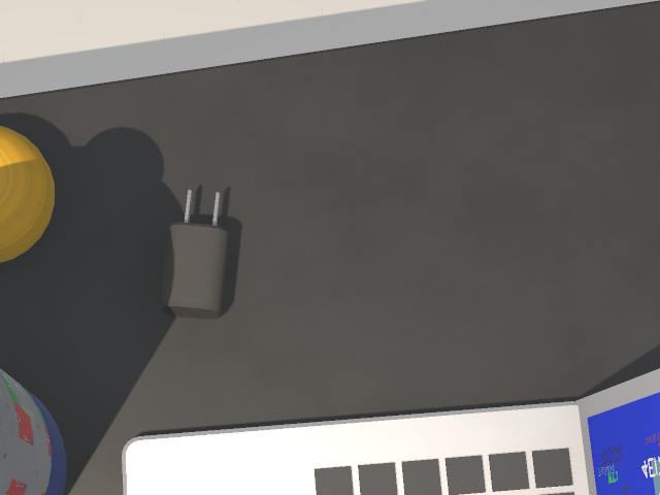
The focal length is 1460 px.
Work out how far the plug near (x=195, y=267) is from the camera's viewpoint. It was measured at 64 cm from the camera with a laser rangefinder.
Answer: 64 cm
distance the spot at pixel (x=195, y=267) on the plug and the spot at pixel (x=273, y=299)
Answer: around 4.4 cm
